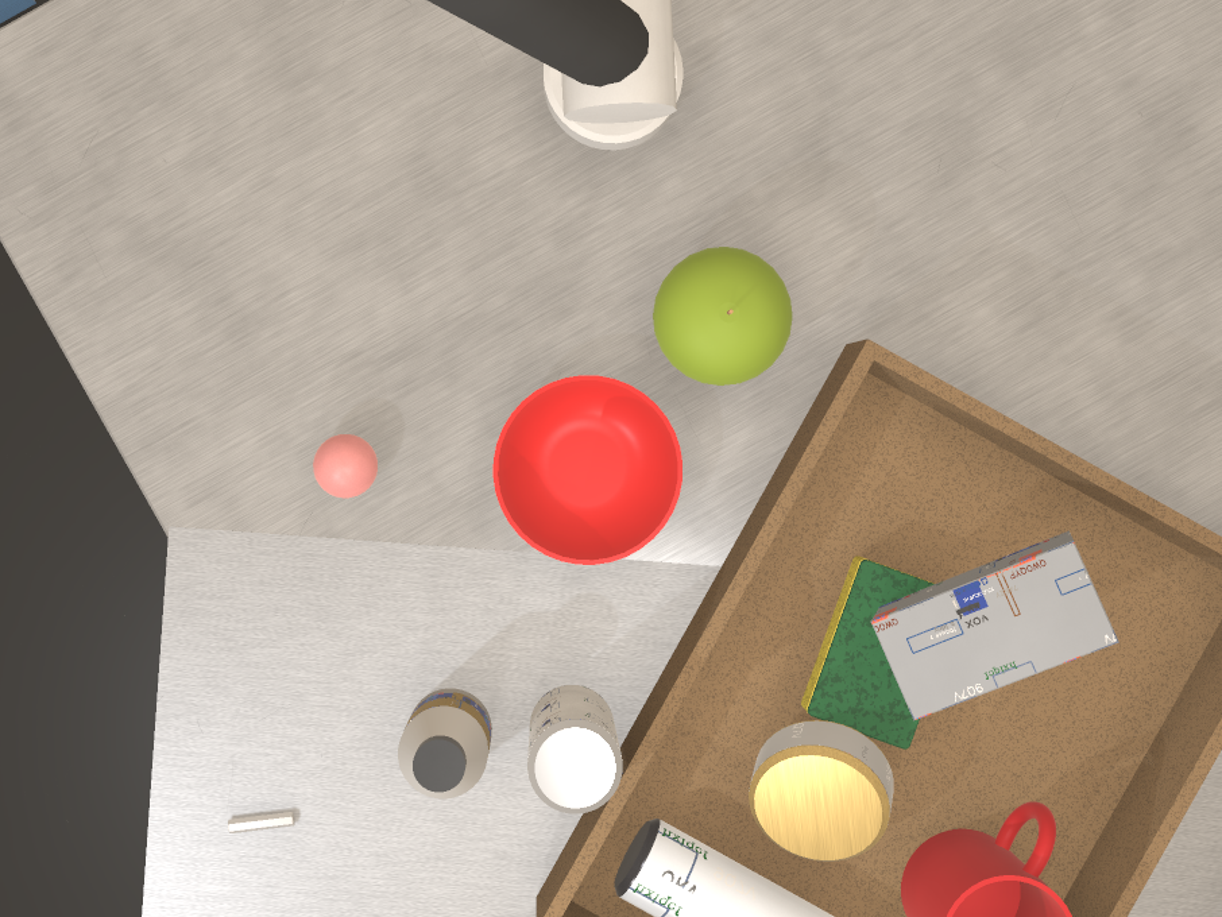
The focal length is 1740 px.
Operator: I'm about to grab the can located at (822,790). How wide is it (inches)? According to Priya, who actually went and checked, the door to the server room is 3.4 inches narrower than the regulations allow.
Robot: 3.3 inches
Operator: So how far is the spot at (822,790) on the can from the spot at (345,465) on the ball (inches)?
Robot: 13.6 inches
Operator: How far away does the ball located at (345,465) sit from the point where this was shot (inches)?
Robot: 41.5 inches
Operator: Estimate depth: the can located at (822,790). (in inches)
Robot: 40.9 inches
